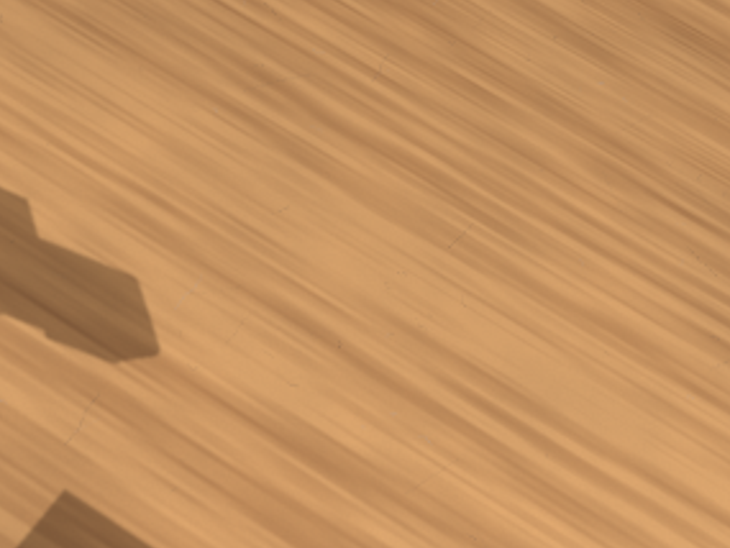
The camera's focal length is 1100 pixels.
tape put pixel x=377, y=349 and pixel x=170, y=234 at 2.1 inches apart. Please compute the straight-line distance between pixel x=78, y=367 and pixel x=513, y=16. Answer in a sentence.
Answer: I get 6.8 inches.
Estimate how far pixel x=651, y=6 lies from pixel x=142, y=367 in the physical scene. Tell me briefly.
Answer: 8.2 inches
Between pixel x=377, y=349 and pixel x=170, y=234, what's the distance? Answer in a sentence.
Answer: You said it's 2.1 inches.
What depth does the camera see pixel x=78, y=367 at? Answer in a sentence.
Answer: It's 8.7 inches away.
